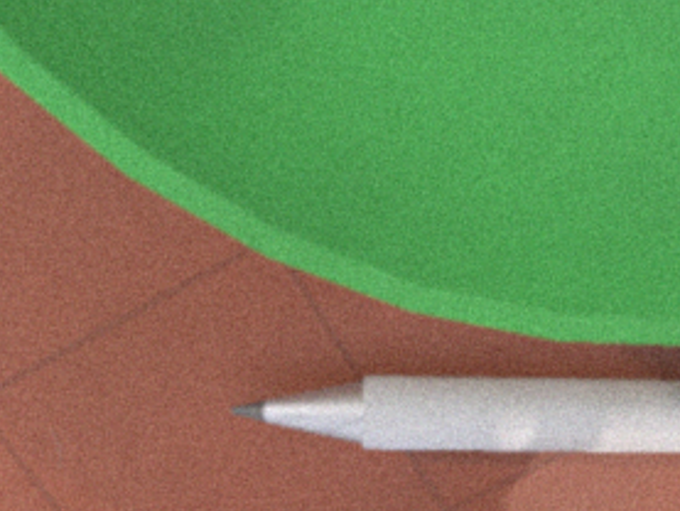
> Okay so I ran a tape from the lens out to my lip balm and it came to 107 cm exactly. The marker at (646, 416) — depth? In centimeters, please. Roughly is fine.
16 cm.
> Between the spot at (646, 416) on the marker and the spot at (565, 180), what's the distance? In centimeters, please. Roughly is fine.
Just about 5 cm.
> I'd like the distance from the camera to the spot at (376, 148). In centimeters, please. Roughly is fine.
Looks like 12 cm.
